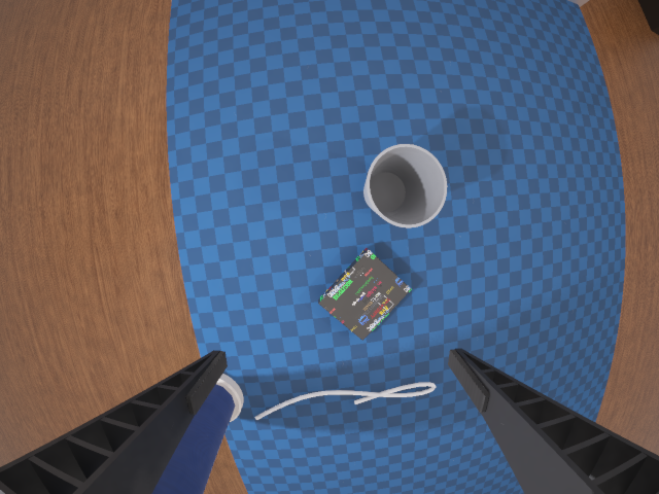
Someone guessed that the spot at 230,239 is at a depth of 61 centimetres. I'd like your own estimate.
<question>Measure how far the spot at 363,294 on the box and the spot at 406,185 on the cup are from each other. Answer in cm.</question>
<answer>15.1 centimetres</answer>
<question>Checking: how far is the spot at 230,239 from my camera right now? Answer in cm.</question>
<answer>40.4 centimetres</answer>
